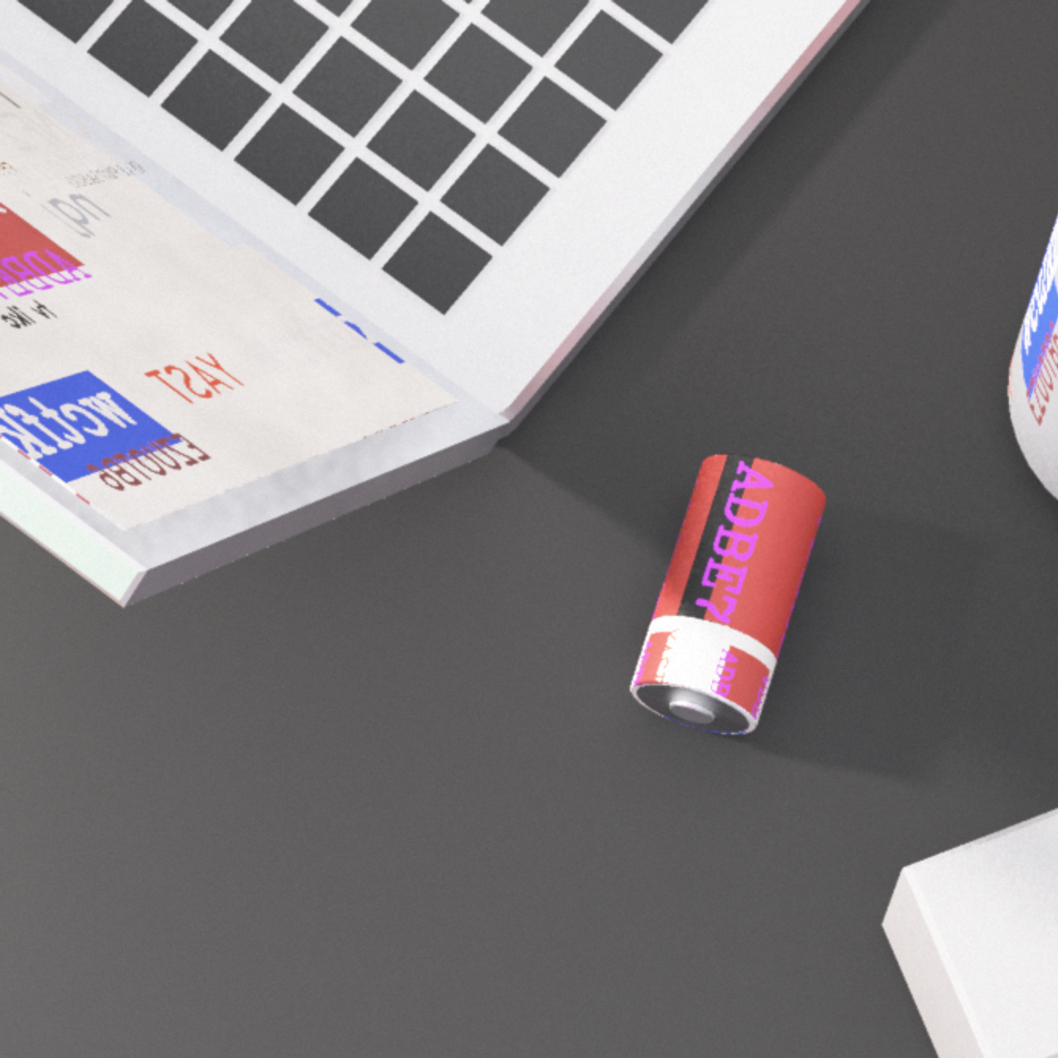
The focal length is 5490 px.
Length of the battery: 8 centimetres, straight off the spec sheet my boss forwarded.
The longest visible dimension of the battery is 8 centimetres.
